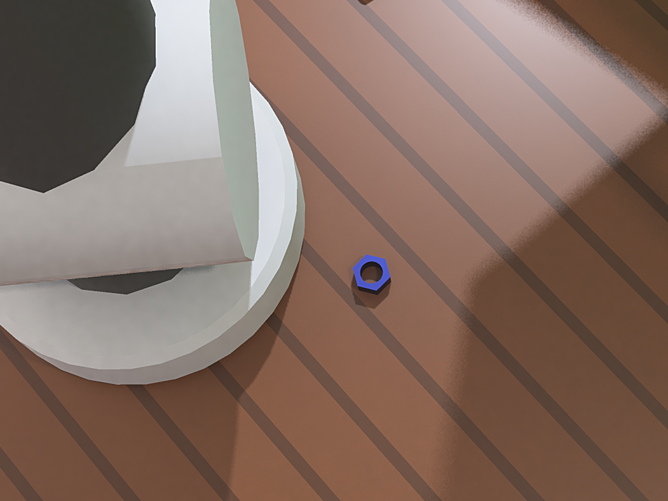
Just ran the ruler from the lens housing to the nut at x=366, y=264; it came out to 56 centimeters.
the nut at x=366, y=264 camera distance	56 centimeters
